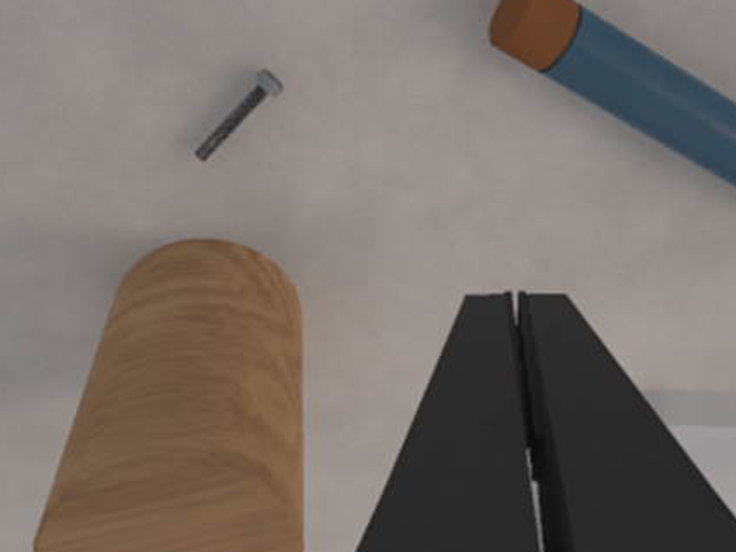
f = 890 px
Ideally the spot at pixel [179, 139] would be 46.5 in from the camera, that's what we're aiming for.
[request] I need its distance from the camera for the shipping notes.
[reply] about 7.2 in
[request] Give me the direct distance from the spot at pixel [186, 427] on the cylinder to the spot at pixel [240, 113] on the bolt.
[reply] about 2.6 in
